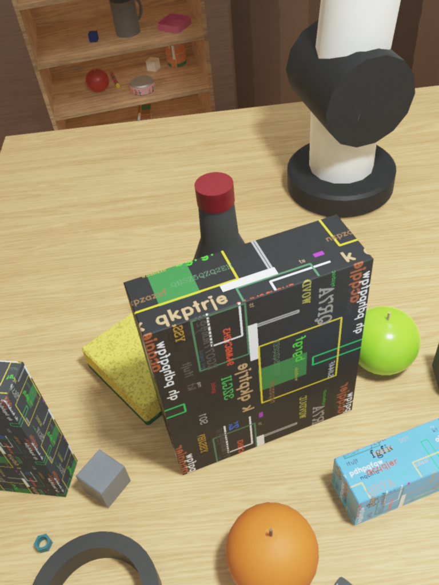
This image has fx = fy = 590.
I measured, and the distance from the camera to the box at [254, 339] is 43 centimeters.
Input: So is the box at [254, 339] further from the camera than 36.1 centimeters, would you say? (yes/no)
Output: Yes
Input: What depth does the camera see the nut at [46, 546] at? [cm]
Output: 49.1 centimeters
